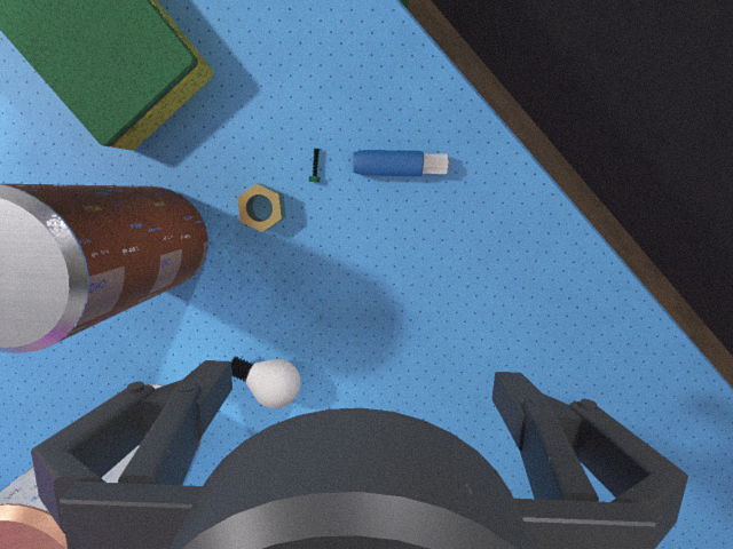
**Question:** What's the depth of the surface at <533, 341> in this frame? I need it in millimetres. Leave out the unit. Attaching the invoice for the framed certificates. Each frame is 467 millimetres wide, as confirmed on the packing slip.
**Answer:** 280

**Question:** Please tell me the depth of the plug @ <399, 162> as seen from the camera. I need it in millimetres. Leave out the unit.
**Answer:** 246

